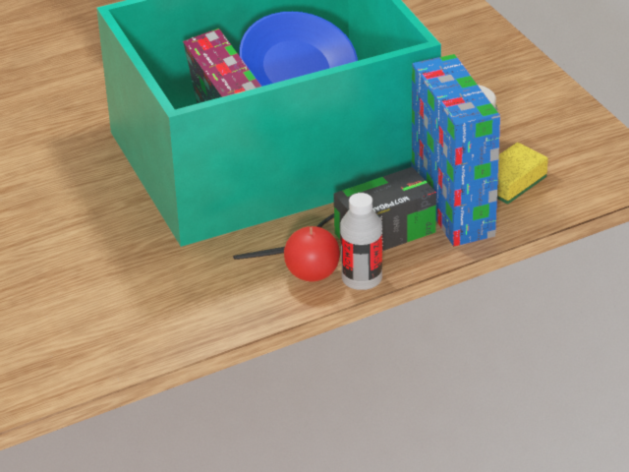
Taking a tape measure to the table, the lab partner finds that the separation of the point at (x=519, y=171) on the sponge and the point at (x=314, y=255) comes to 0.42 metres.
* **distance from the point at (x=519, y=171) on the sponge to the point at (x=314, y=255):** 0.42 metres
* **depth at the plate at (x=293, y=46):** 3.34 metres
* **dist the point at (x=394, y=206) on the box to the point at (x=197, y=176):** 0.32 metres
